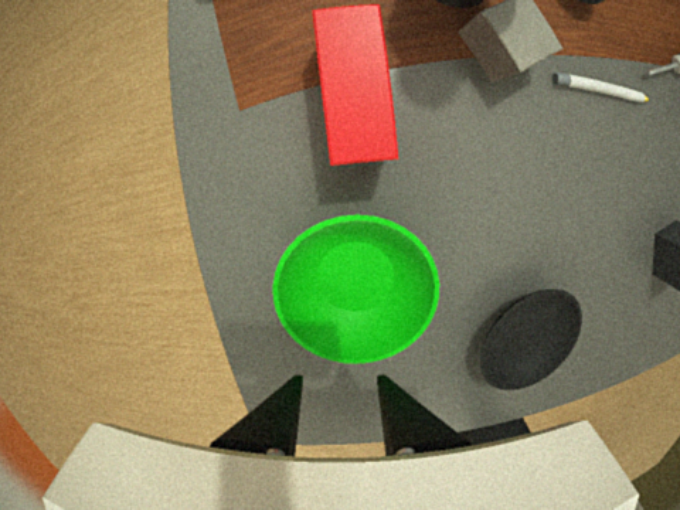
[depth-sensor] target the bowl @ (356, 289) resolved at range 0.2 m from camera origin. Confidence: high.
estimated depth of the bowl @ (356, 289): 0.2 m
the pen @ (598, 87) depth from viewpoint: 0.14 m
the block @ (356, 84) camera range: 0.119 m
